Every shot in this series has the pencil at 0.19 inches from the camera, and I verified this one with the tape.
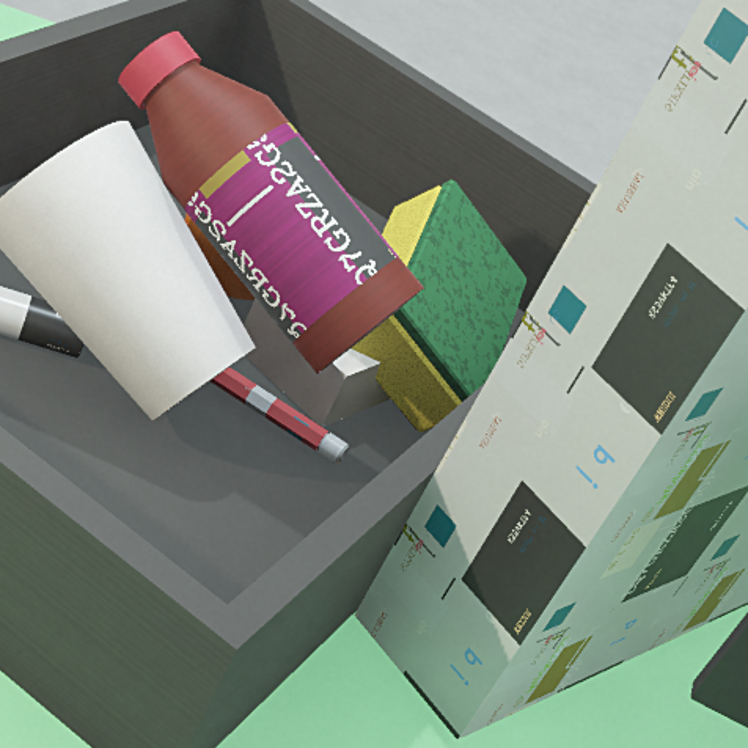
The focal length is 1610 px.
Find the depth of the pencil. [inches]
About 25.6 inches, going by the photo. Is 0.19 inches a typo?

